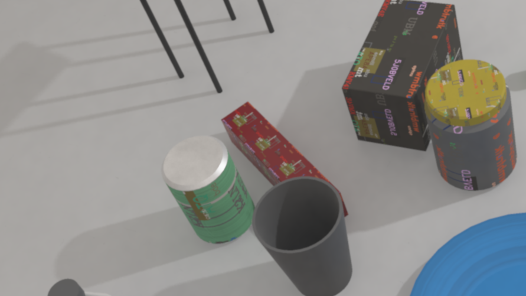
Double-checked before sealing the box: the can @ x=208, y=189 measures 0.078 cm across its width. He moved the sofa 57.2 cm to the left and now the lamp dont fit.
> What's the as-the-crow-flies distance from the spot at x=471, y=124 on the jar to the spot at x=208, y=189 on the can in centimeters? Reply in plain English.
Somewhere around 27.9 cm.
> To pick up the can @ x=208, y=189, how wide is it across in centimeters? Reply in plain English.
About 7.1 cm, going by the photo. Is 0.078 cm a typo?
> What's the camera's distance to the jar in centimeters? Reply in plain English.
I'd estimate 92.7 cm.
